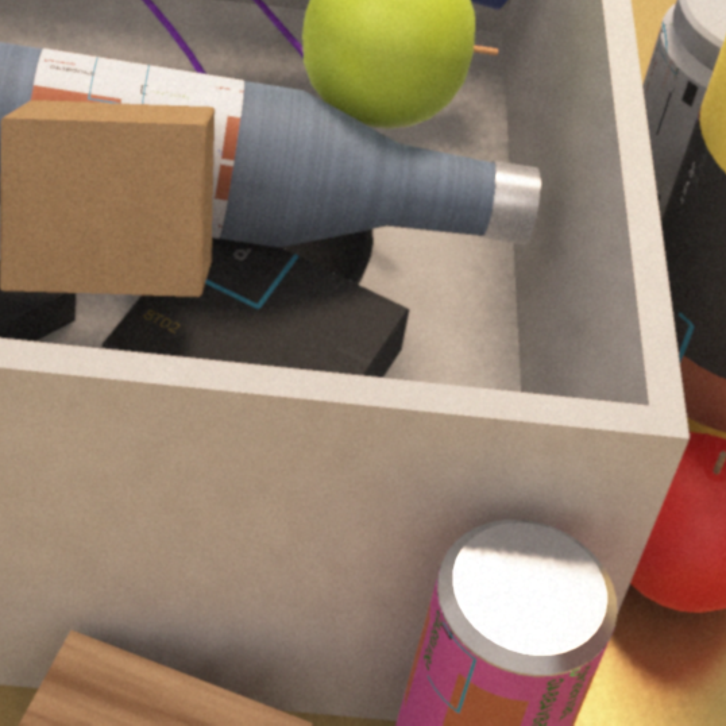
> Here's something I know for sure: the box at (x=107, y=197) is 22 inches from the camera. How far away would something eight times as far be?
176 inches
